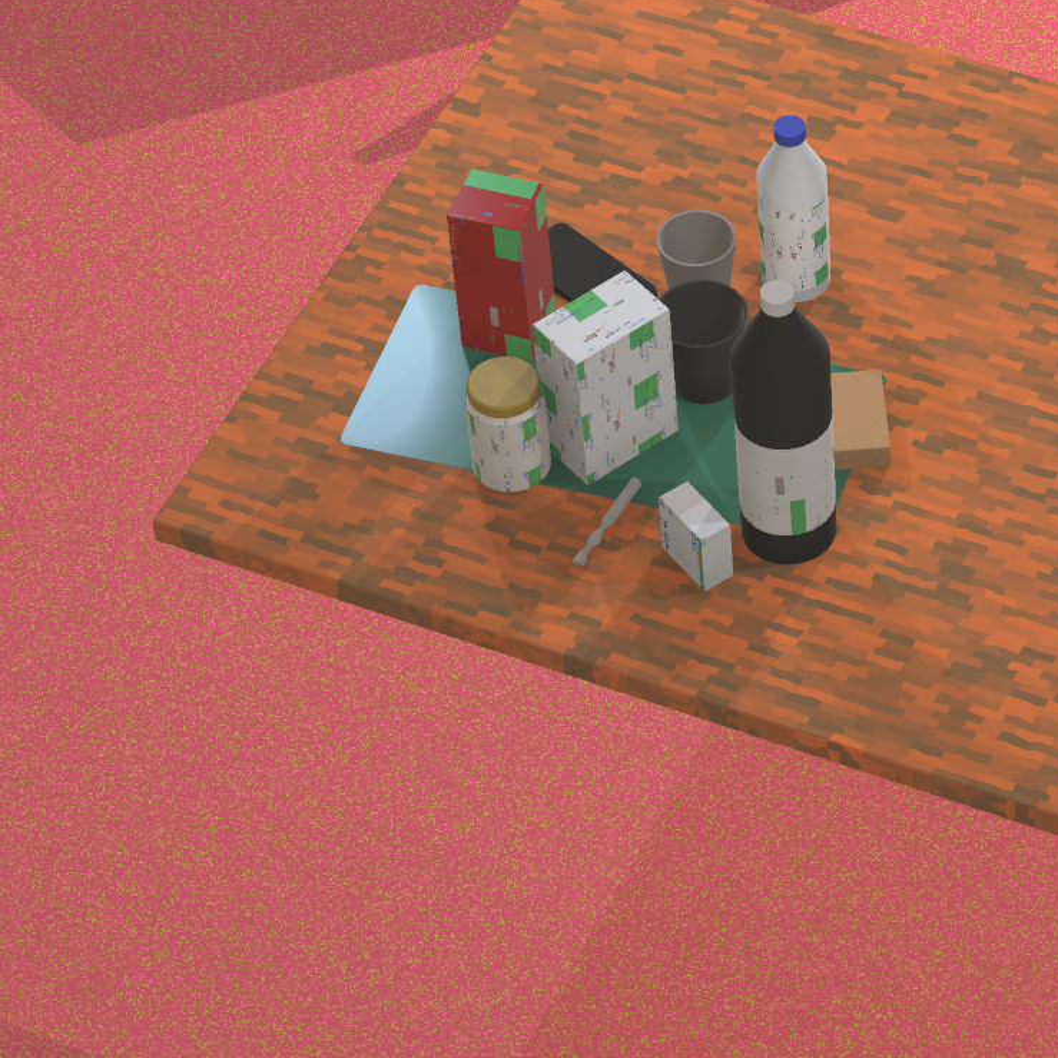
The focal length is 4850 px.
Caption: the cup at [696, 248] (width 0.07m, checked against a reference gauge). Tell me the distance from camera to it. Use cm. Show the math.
Actual size = 7.0 cm (from the question)
Endpoints: (659, 250), (734, 247)
Size in the image = sqrt((734 - 659)^2 + (250 - 247)^2) = 75 px
Distance = focal length * actual size / size in the image = 4850 * 7.0 / 75 = 452.7 cm
